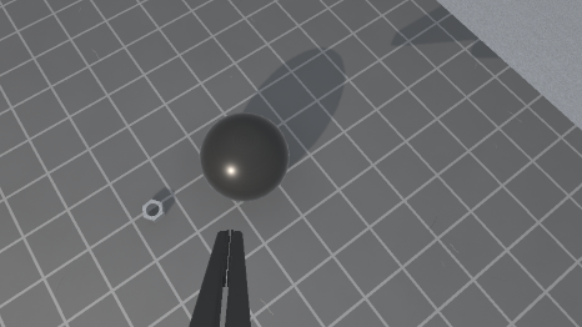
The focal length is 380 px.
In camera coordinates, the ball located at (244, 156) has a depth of 21 cm.
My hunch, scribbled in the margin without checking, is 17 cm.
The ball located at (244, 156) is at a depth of 21 cm.
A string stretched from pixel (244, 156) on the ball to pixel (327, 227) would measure 8 cm.
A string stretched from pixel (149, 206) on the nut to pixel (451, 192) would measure 21 cm.
